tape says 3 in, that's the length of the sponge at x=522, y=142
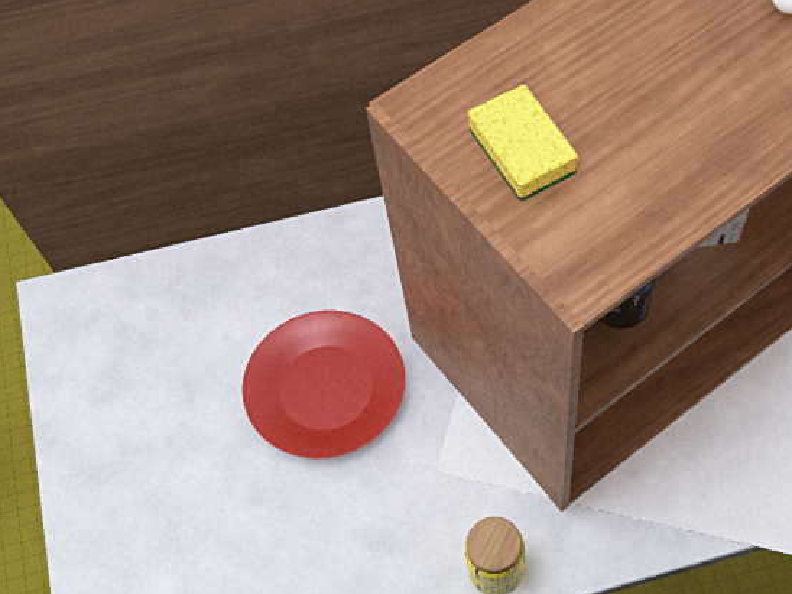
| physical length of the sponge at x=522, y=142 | 3 in |
